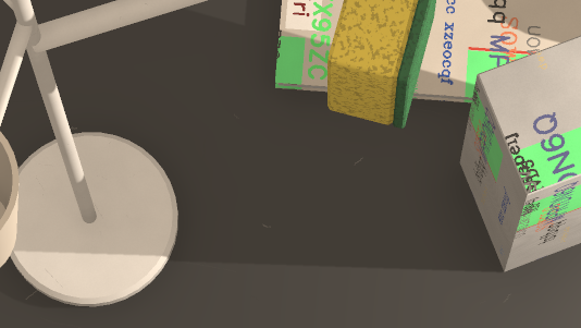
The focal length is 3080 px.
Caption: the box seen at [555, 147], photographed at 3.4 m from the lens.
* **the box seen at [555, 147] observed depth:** 3.4 m
